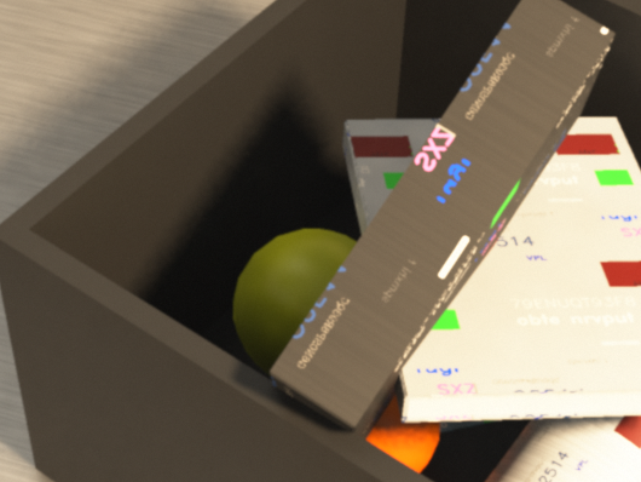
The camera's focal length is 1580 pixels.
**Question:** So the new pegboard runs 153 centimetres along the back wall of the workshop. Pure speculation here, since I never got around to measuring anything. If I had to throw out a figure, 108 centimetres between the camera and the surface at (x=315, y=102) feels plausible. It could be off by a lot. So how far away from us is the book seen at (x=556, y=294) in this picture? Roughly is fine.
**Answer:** Roughly 66 centimetres from the viewpoint.

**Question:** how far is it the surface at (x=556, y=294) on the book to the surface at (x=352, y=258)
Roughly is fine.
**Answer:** Somewhere around 11 centimetres.

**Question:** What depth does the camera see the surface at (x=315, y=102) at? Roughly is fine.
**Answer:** 81 centimetres, roughly.

